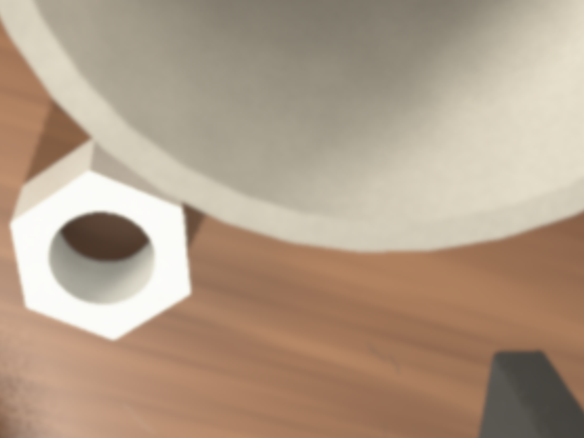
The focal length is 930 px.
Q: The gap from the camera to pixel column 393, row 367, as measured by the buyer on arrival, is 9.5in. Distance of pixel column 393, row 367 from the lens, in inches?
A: 9.5in, as you mentioned.
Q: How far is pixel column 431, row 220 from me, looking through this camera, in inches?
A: The depth is 3.7in.
